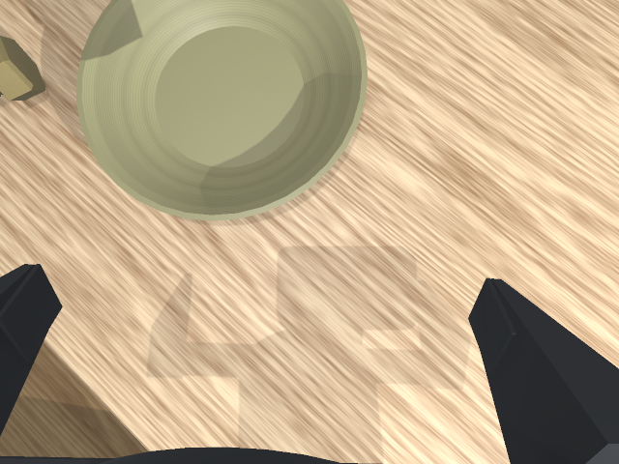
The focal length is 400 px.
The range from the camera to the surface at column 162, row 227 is 23cm.
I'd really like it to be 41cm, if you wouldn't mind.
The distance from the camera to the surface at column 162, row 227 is 23cm.
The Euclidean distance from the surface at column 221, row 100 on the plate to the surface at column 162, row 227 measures 8cm.
